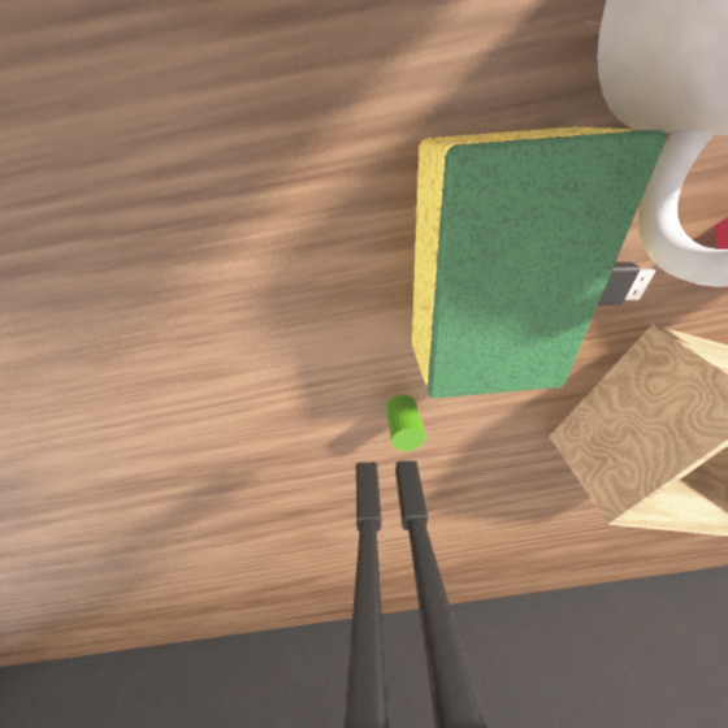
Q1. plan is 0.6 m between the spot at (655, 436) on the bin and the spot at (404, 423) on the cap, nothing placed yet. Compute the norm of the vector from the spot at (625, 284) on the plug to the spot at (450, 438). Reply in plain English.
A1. They're about 0.125 m apart.

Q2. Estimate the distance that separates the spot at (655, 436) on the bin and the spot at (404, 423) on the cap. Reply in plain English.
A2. It's about 0.121 m.

